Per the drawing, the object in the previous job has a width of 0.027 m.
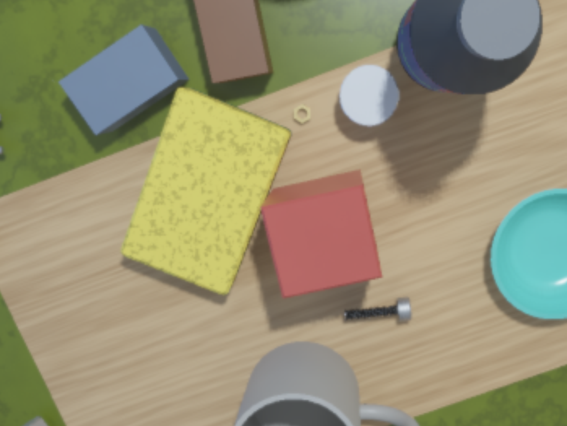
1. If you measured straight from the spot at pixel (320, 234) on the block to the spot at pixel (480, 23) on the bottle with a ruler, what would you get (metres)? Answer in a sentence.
As the crow flies, the spot at pixel (320, 234) on the block to the spot at pixel (480, 23) on the bottle is 0.154 m.
